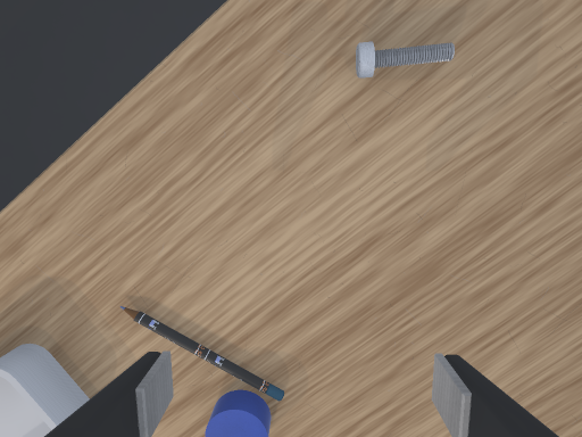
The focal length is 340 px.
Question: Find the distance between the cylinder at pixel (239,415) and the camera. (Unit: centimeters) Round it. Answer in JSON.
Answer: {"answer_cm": 23}

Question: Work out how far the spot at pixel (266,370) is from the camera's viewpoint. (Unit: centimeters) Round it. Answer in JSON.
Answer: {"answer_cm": 25}

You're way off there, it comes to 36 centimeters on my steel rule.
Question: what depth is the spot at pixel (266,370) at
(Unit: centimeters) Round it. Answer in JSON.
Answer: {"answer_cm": 36}

